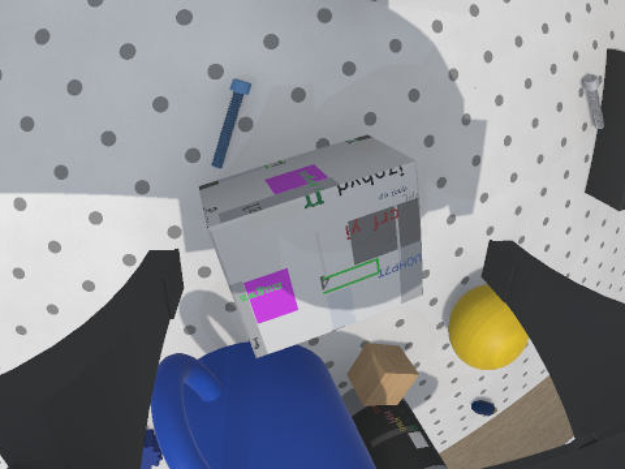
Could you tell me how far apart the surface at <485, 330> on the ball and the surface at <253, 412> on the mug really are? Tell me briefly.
Somewhere around 106mm.
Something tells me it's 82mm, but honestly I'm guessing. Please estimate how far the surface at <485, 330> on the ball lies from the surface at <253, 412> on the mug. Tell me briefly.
approx 106mm
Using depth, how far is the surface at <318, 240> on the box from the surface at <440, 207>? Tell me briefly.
Roughly 78mm.
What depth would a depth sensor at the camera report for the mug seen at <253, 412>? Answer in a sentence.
I'd estimate 134mm.
